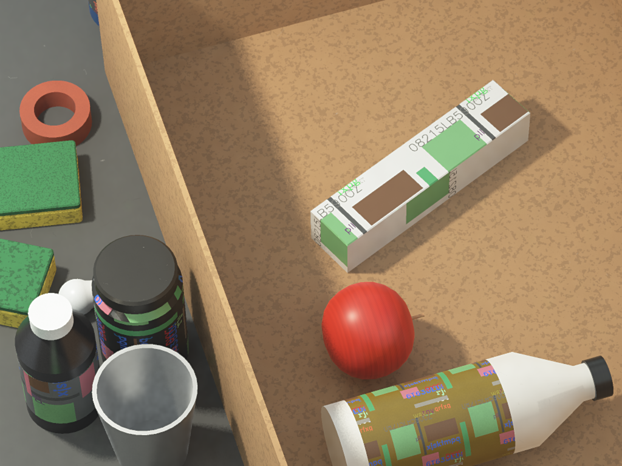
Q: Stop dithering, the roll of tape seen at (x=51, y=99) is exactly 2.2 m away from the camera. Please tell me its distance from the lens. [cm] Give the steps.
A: Distance ~ 220.0 cm (from the question)
No estimate is needed, so the answer is 220.0 cm.
